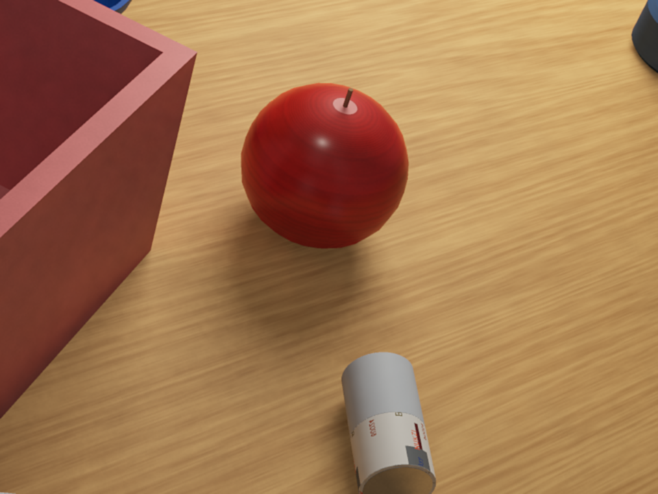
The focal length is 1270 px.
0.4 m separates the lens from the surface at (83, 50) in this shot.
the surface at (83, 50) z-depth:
0.4 m
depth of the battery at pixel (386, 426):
0.39 m
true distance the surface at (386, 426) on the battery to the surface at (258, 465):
0.042 m
